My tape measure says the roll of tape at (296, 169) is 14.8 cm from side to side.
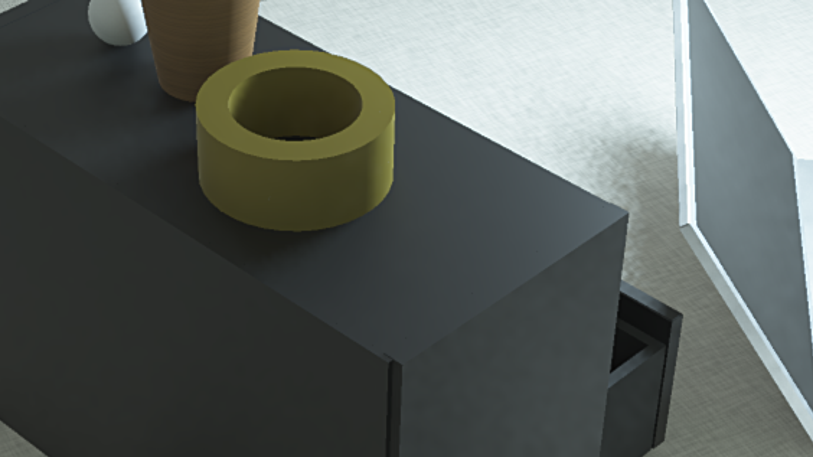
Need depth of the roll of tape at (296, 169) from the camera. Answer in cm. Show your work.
Real size = 14.8 cm (given)
Opposite edges: (198, 140), (392, 140)
Size in the image = 392 - 198 = 194 px
Focal length ≈ 2040 px
Depth = focal length * real size / size in the image = 2040 * 14.8 / 194 = 155.6 cm
